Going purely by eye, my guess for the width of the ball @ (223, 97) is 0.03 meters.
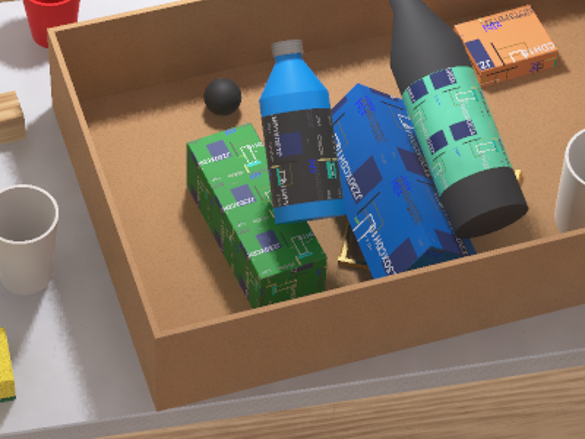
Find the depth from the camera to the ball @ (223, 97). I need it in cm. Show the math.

True span ≈ 3.8 cm
Edges: (204, 96), (240, 96)
Apparent span = 240 − 204 = 36 px
Focal length ≈ 2410 px
Depth = focal length × true span / apparent span = 2410 × 3.8 / 36 = 254.4 cm
